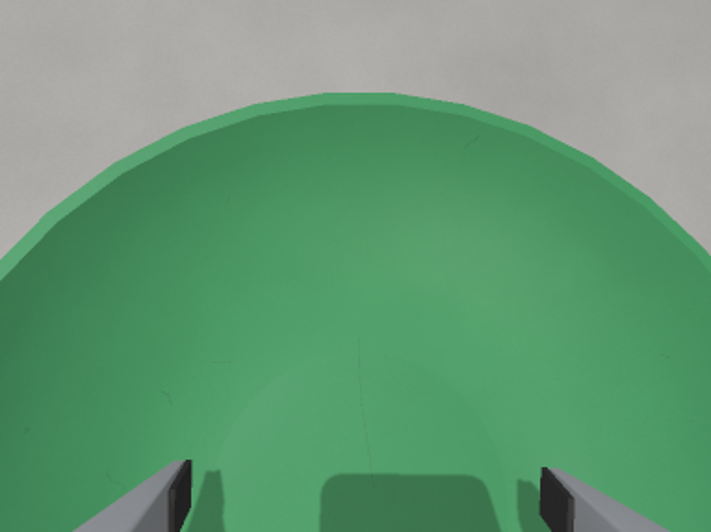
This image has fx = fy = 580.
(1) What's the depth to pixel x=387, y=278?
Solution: 161 mm.
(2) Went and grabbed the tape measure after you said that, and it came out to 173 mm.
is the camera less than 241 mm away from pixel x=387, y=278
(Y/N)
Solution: Y.
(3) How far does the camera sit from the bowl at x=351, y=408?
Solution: 168 mm.
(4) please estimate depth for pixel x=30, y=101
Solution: 177 mm.
